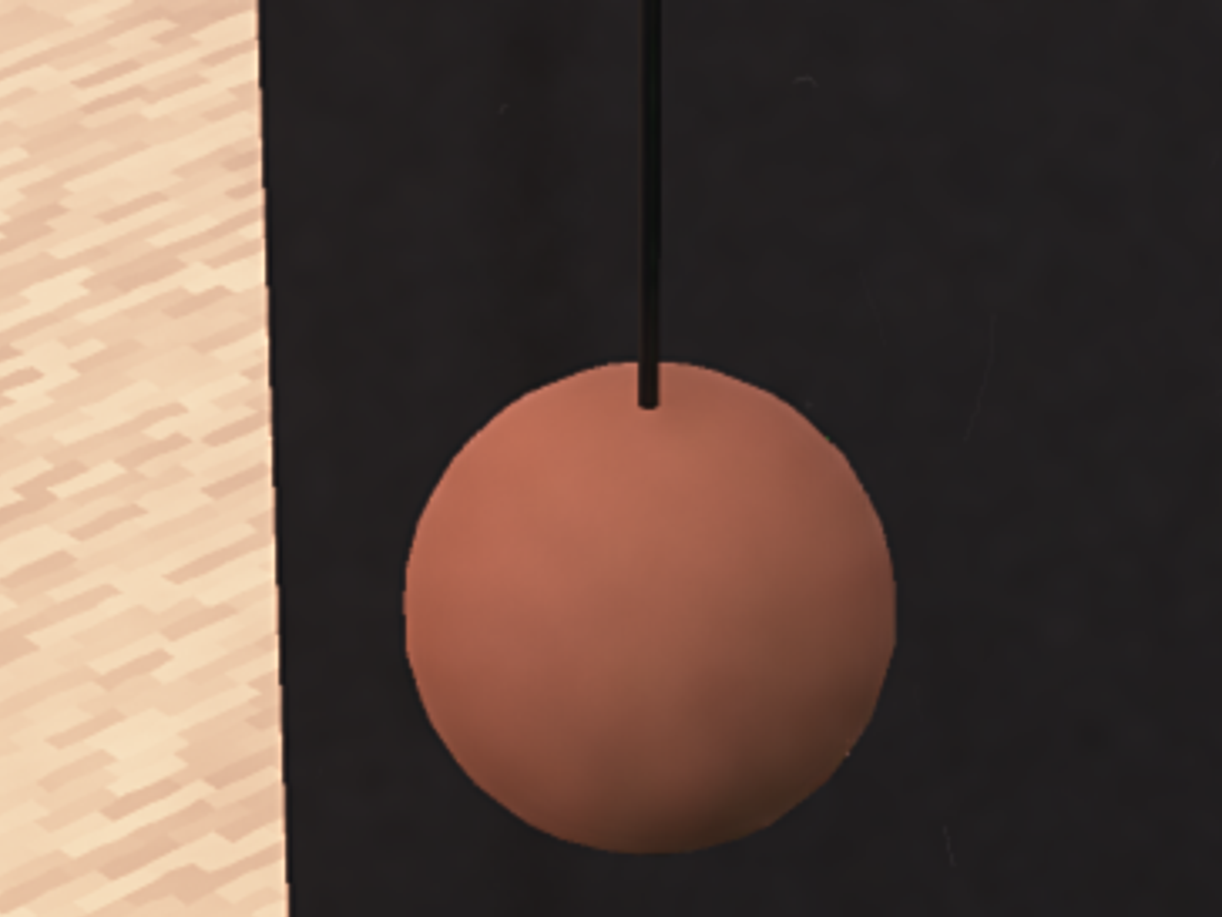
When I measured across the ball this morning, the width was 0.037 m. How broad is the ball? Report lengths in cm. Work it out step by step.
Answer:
Physical span ≈ 3.7 cm, as given
So the width is 3.7 cm.
